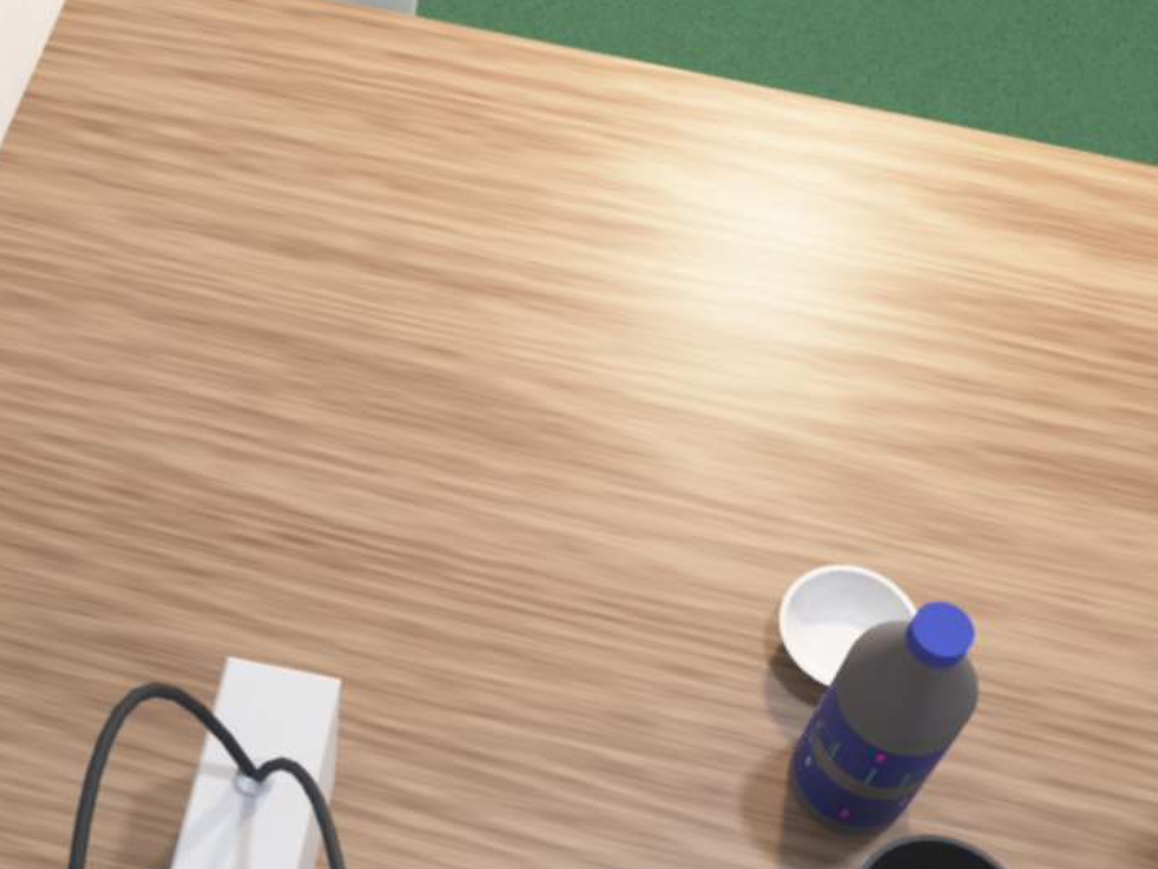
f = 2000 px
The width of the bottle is 6.5 centimeters.
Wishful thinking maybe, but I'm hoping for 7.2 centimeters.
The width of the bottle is 6.5 centimeters.
